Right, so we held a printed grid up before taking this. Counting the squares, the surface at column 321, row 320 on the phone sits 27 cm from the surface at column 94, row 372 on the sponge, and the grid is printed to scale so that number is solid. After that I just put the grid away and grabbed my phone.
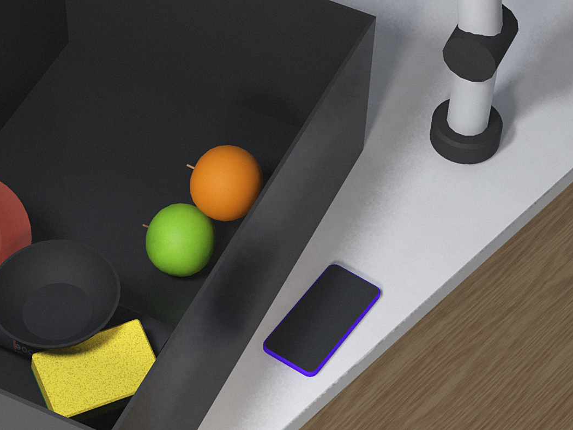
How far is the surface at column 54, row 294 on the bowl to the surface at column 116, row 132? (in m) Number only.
0.32
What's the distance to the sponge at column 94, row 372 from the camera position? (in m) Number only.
1.61
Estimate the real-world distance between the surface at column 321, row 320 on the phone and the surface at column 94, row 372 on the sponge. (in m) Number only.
0.27
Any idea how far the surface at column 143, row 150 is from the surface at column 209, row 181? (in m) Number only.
0.19
